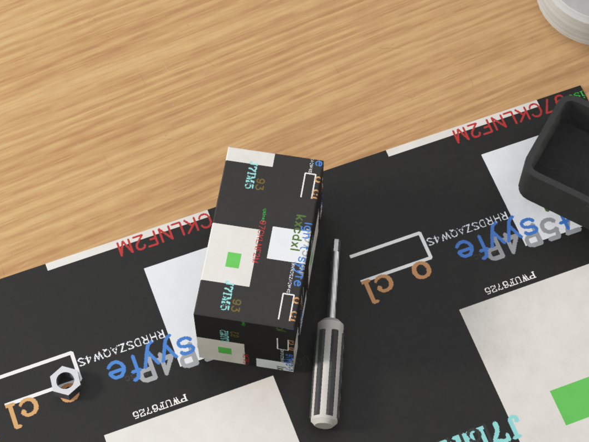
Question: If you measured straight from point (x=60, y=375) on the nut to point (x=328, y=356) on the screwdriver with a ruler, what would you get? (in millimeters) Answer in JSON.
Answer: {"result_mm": 186}

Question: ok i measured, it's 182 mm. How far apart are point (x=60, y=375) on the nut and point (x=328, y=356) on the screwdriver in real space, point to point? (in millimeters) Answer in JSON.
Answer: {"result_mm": 182}

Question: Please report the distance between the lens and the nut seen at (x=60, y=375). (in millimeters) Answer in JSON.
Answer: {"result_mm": 1097}

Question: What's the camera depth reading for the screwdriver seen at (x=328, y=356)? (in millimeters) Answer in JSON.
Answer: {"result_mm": 1090}

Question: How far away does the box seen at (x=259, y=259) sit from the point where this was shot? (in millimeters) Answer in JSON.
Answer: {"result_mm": 1058}

